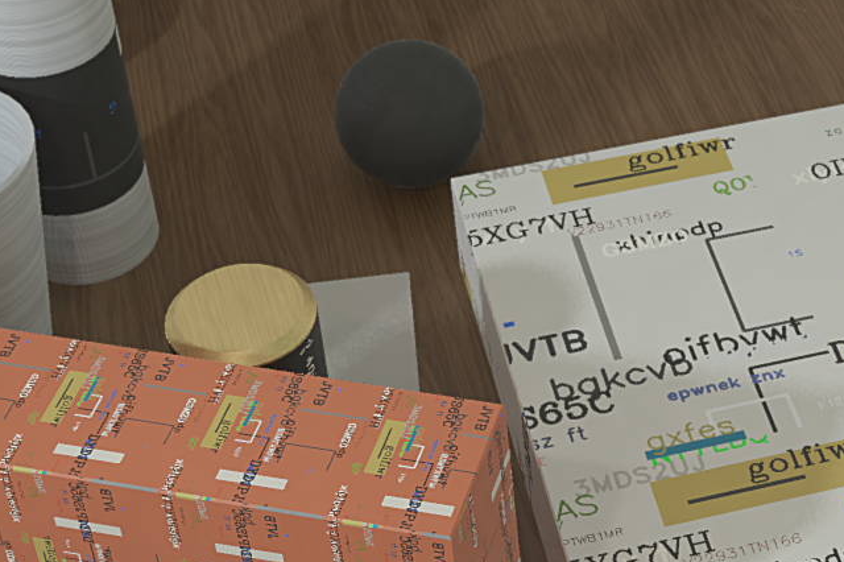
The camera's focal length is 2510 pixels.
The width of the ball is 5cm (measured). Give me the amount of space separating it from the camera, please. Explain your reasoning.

Physical span ≈ 5.0 cm, as given
Opposite edges: (343, 80), (476, 147)
Apparent span = √((476 - 343)² + (147 - 80)²) = 149 px
Depth = focal length · physical span / apparent span = 2510 · 5.0 / 149 = 84.2 cm
